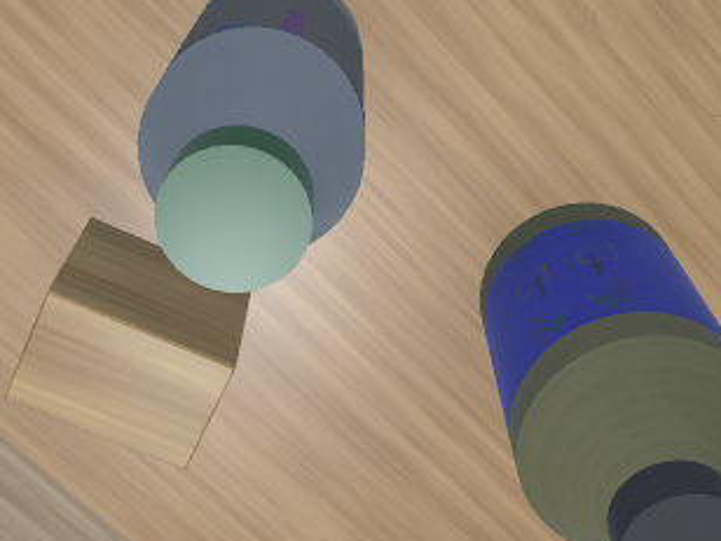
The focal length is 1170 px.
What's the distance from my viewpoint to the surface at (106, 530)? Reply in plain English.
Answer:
It's 414 mm away.
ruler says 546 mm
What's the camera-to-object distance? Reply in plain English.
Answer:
That's 546 mm.
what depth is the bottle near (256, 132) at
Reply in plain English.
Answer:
The depth is 295 mm.
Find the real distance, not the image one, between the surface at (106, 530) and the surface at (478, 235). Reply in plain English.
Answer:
It comes to 224 mm.
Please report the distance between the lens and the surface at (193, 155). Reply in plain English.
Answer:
Depth: 284 mm.
